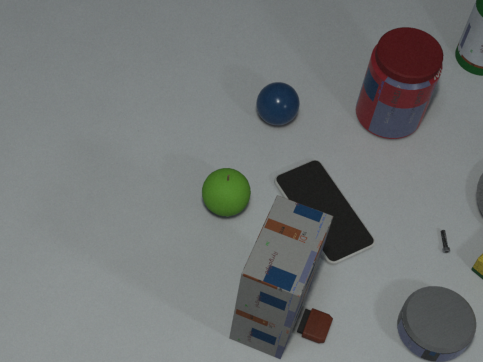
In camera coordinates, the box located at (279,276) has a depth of 1029 millimetres.
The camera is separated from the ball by 1288 millimetres.
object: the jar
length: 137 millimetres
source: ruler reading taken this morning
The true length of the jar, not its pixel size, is 137 millimetres.
